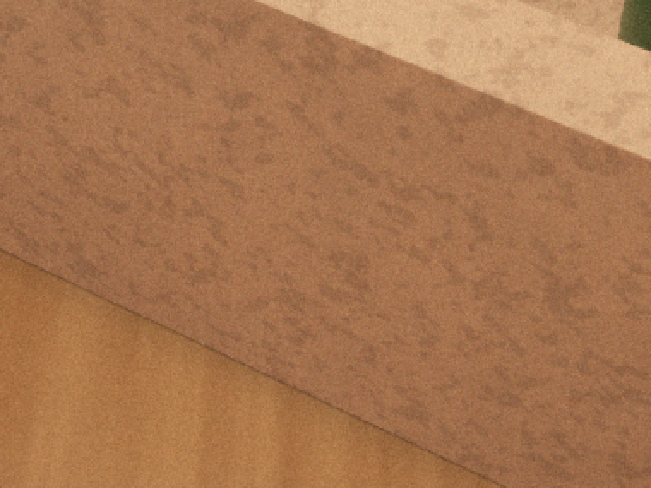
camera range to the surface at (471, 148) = 7.2 inches
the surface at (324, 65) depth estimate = 7.3 inches
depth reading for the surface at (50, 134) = 8.9 inches
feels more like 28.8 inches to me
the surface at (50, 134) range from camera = 8.9 inches
